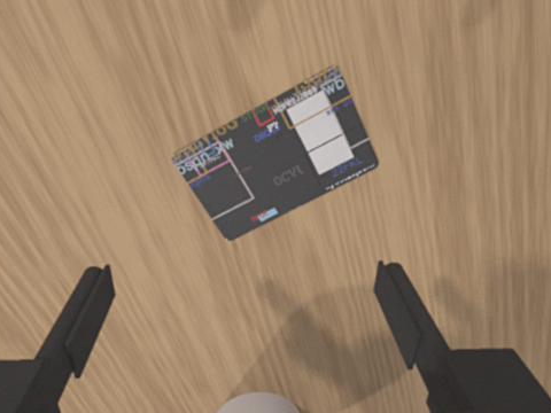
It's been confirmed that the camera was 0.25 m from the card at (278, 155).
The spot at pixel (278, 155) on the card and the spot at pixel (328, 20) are 0.08 m apart.
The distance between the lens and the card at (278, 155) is 0.25 m.
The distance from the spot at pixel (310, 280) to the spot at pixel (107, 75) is 0.186 m.
